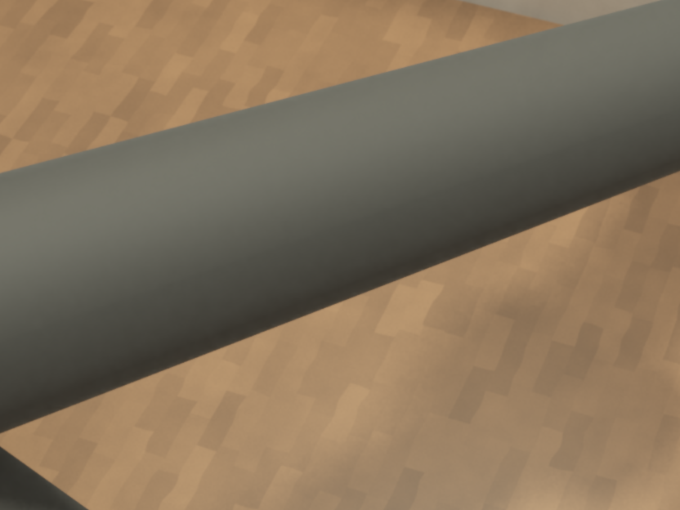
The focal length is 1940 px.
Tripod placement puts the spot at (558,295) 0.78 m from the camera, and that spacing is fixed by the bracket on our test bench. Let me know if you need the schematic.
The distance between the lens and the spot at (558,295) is 0.78 m.
